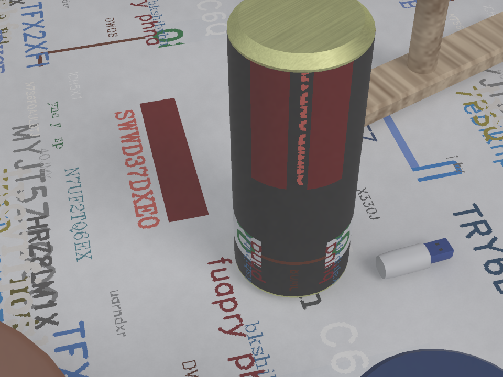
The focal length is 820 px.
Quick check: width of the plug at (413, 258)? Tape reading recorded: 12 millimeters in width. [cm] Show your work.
Actual size ≈ 1.2 cm, as given
So the width is 1.2 cm.
